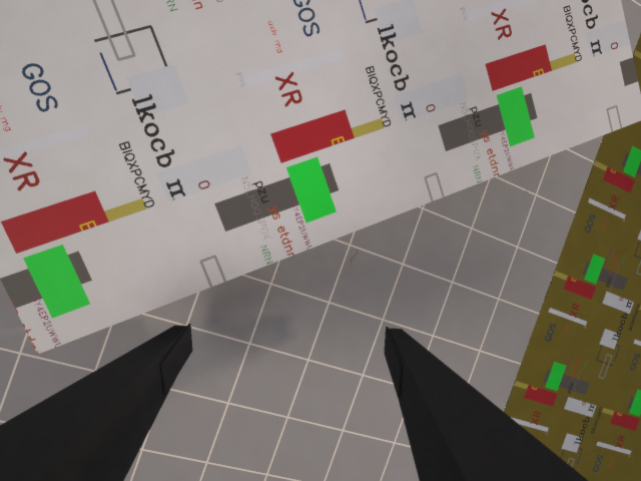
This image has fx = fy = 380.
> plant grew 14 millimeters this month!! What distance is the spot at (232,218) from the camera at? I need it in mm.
Approximately 124 millimeters
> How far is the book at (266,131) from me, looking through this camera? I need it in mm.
Approximately 124 millimeters
